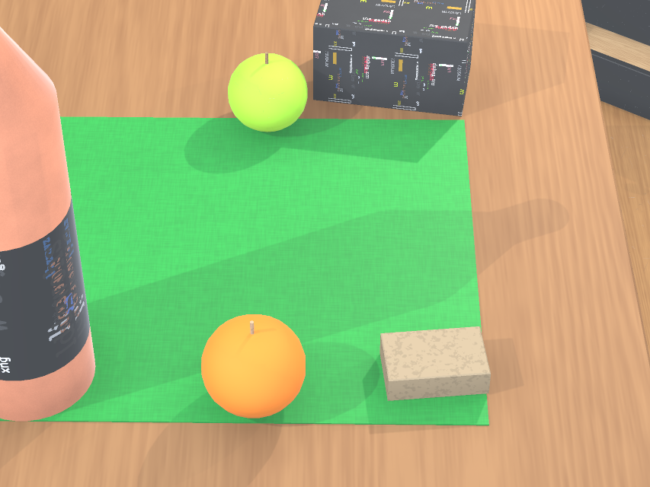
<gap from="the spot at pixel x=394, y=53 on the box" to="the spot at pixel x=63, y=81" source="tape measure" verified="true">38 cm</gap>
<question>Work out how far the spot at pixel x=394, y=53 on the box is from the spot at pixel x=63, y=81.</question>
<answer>38 cm</answer>
